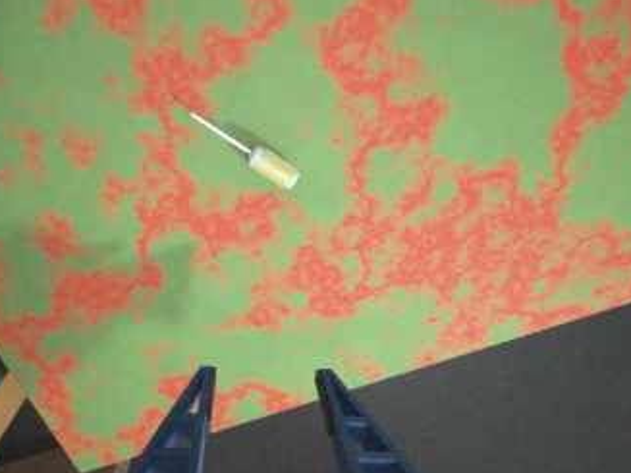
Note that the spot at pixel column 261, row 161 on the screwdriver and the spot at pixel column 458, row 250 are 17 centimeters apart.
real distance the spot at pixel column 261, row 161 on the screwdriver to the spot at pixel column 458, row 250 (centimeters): 17
